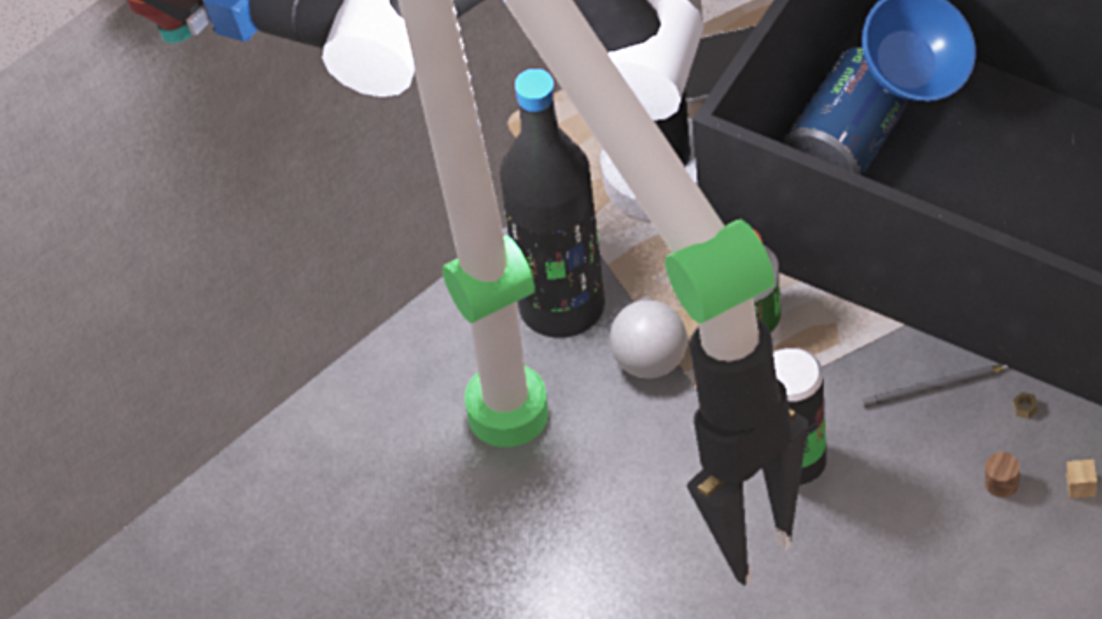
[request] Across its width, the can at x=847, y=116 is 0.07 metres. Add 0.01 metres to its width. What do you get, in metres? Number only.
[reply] 0.08
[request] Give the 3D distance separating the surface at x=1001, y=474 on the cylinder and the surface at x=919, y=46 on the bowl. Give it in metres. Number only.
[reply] 0.42
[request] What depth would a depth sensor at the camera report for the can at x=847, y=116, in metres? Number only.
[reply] 3.81
